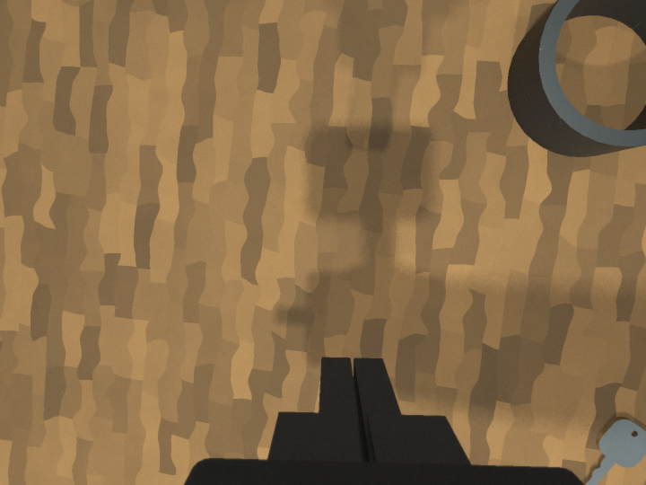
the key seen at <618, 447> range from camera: 27 cm
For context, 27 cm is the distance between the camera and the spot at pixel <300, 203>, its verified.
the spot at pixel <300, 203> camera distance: 27 cm
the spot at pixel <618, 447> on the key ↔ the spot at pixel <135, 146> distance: 36 cm
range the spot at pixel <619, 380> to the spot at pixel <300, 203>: 23 cm
